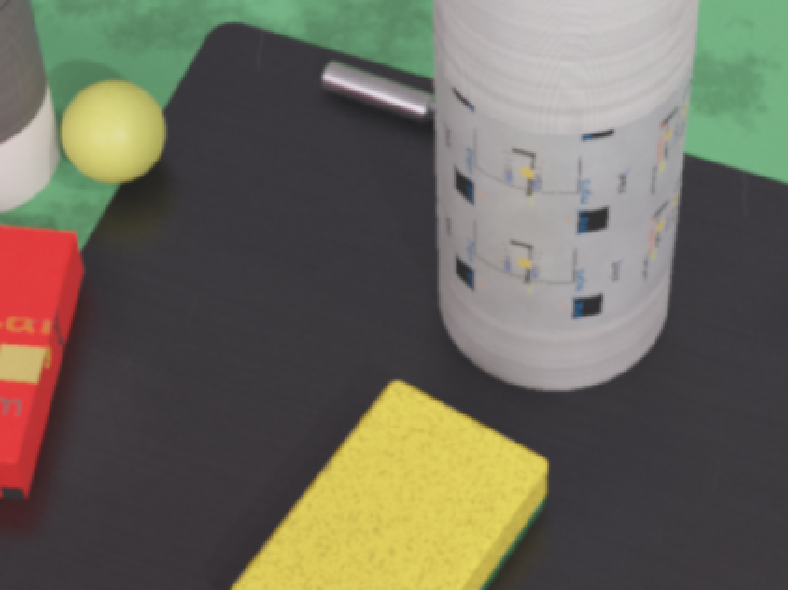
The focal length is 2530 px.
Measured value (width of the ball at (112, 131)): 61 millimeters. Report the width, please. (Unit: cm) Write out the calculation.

Physical span = 6.1 cm (your figure)
Answer: 6.1 cm
